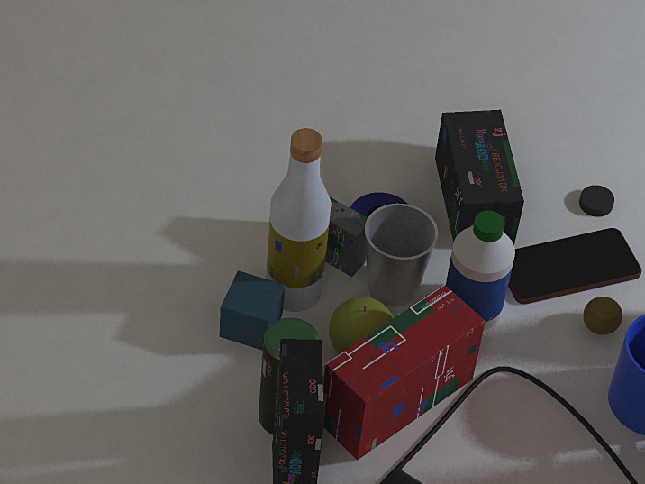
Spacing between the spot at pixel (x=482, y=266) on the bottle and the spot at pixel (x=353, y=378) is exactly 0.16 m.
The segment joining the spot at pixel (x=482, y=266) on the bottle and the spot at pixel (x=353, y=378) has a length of 0.16 m.
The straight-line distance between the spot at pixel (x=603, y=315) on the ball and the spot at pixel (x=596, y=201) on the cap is 0.15 m.
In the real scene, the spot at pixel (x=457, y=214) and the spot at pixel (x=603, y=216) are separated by 0.15 m, point to point.
